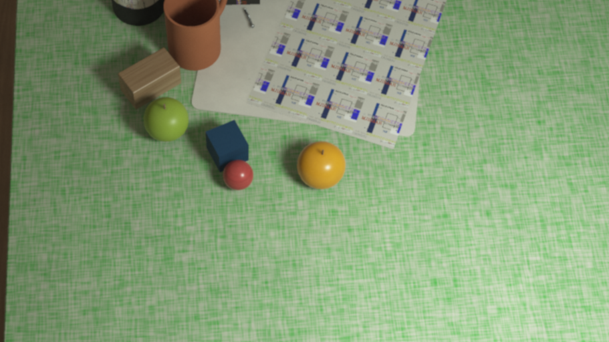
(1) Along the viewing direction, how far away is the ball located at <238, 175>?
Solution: roughly 151 cm
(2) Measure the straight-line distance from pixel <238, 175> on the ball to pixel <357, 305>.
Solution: roughly 23 cm
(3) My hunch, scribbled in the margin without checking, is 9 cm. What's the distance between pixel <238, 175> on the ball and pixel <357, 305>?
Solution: roughly 23 cm
